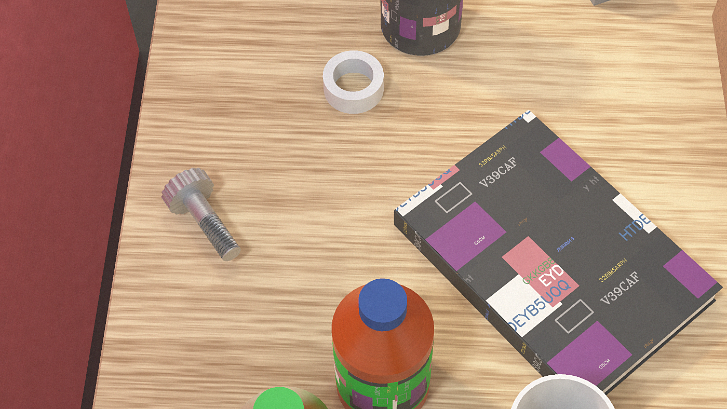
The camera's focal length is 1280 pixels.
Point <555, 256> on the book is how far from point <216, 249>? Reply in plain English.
The 3D distance between point <555, 256> on the book and point <216, 249> comes to 24.6 cm.
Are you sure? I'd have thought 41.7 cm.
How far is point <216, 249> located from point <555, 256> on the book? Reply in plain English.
Straight-line distance, point <555, 256> on the book to point <216, 249>: 24.6 cm.
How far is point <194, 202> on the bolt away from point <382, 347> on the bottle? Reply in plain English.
From point <194, 202> on the bolt to point <382, 347> on the bottle it is 22.2 cm.
